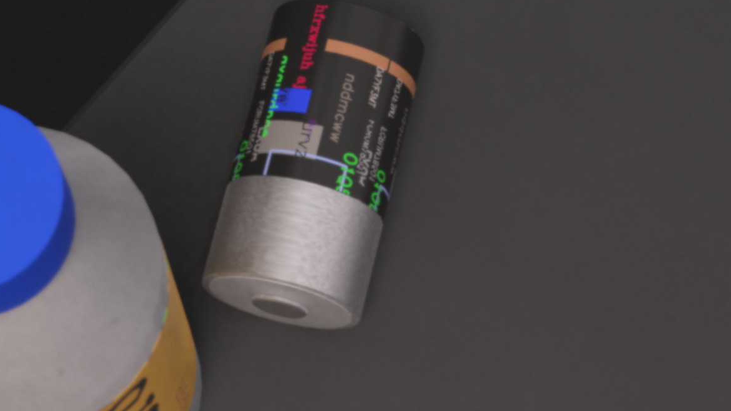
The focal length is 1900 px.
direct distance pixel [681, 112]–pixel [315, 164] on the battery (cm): 8.9
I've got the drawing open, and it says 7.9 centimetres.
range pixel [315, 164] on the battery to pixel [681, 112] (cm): 7.9
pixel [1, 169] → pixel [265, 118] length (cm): 9.9
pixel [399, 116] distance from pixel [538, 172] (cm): 3.4
